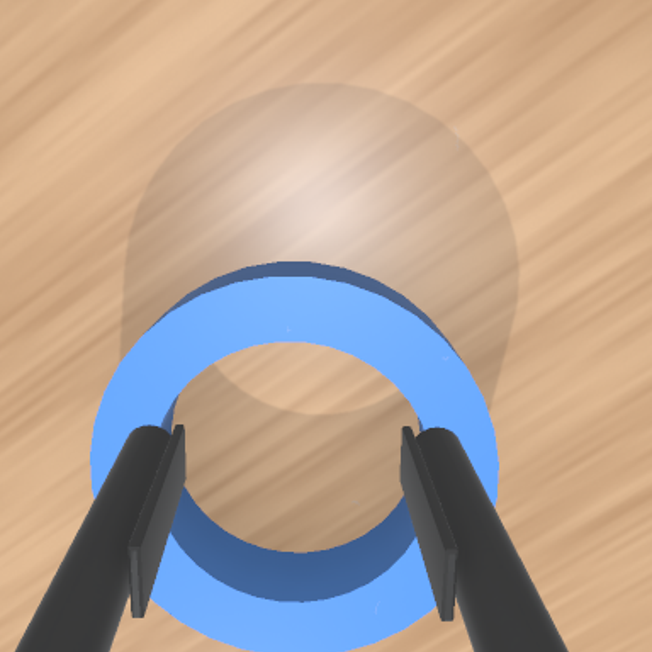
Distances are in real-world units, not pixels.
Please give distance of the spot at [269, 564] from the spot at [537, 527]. approx. 8.3 cm
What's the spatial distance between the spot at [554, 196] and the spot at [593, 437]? approx. 7.3 cm
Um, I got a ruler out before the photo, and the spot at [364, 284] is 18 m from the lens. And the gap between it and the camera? That 18 m doesn't fit this picture. I'd estimate 18 cm.
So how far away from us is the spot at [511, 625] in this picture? approx. 7.1 cm
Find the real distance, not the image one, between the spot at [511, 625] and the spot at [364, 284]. approx. 11.7 cm
